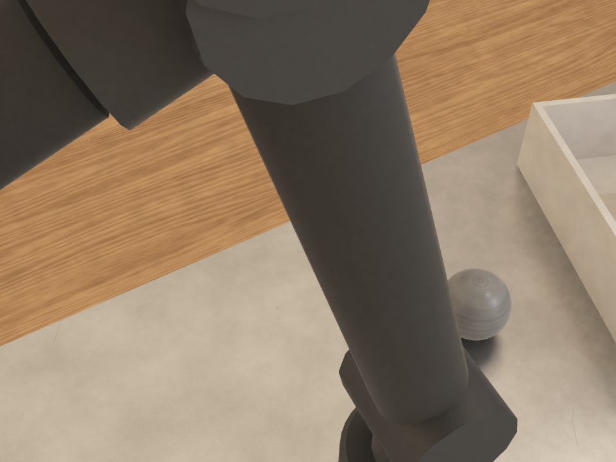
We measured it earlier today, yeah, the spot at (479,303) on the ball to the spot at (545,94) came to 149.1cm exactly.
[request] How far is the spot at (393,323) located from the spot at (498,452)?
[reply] 13.3cm
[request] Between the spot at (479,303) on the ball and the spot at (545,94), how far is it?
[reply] 149.1cm
